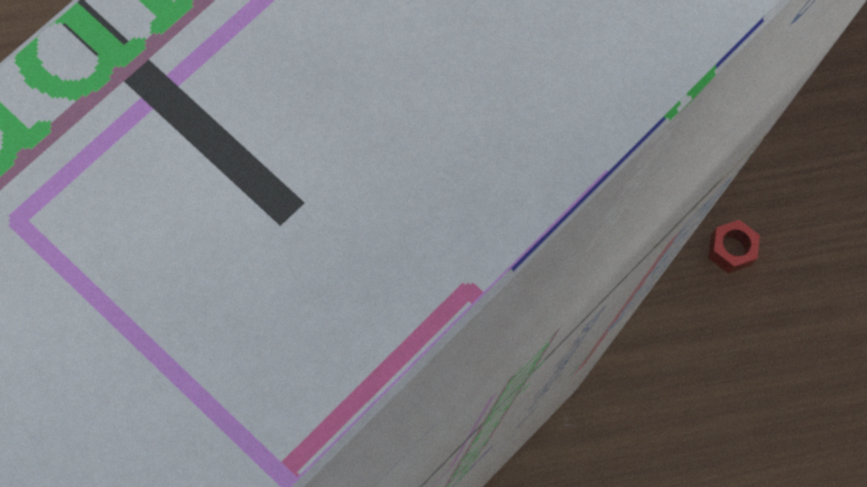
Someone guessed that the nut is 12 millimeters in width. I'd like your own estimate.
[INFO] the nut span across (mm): 14
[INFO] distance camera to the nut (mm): 513
